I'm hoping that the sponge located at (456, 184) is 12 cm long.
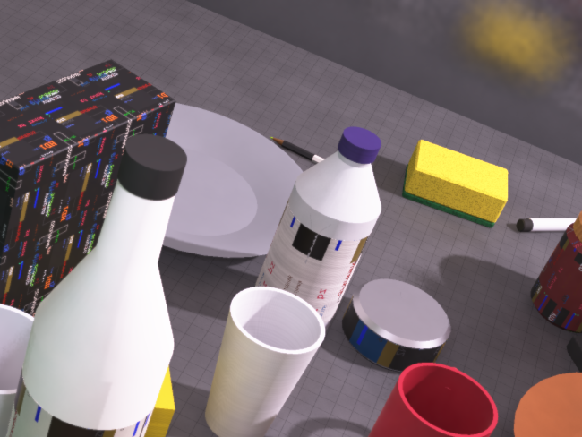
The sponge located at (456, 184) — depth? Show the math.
Actual span ≈ 10.2 cm
Endpoints: (406, 166), (506, 201)
Apparent span = √((506 - 406)² + (201 - 166)²) = 106 px
Focal length ≈ 1170 px
Distance = focal length × actual span / apparent span = 1170 × 10.2 / 106 = 112.6 cm
